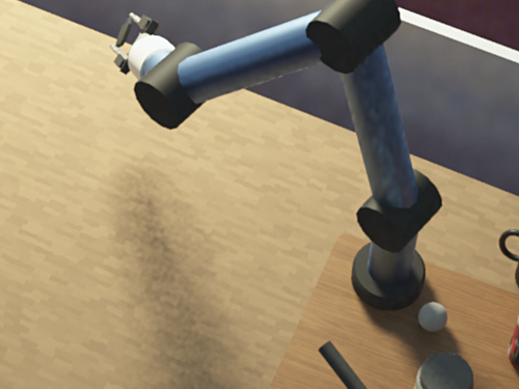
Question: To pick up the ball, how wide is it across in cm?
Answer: 4

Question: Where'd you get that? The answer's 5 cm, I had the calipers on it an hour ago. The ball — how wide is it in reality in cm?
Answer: 5

